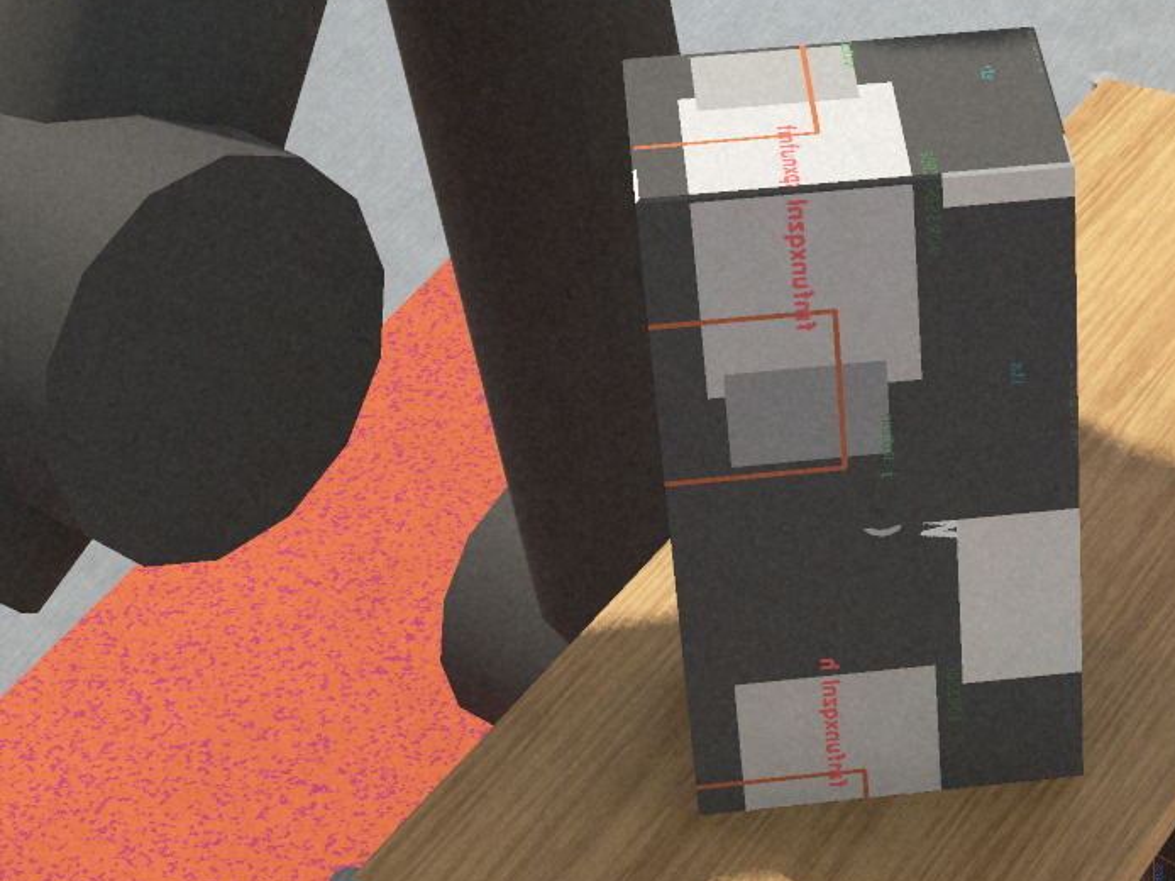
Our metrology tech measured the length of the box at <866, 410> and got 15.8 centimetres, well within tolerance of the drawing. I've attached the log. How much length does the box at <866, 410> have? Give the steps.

Actual size: about 15.8 cm, as given
Answer: 15.8 cm
